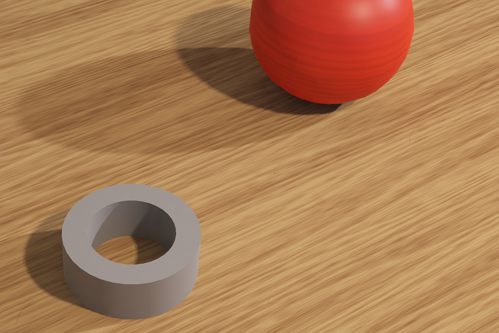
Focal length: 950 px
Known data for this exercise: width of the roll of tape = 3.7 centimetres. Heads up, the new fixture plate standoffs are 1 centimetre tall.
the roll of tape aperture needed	3.7 centimetres
